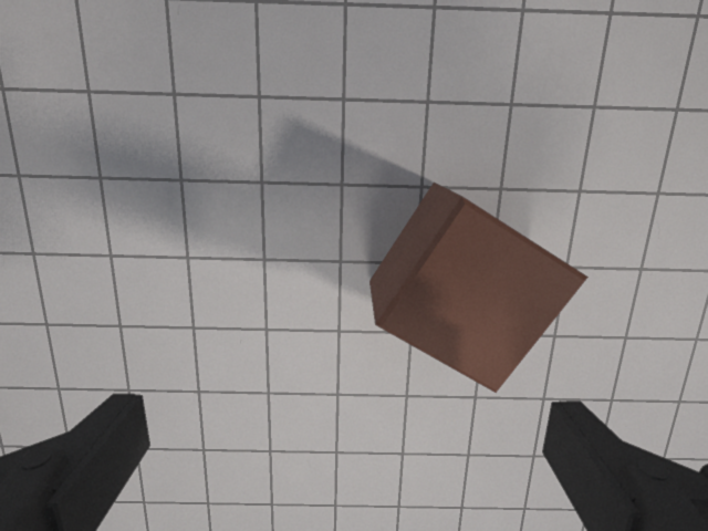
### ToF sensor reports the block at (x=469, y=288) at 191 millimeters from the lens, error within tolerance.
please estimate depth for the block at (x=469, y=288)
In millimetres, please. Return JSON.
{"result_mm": 191}

